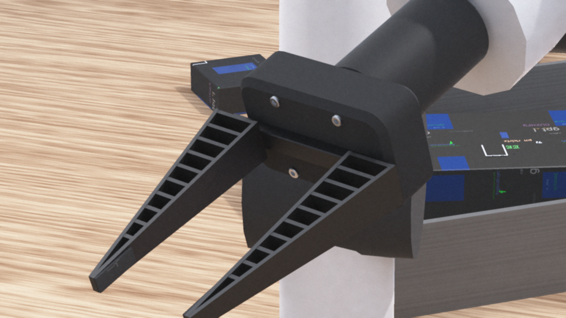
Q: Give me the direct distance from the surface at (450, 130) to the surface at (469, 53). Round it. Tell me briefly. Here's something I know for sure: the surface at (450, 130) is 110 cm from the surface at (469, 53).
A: Based on your figure, 110 cm.
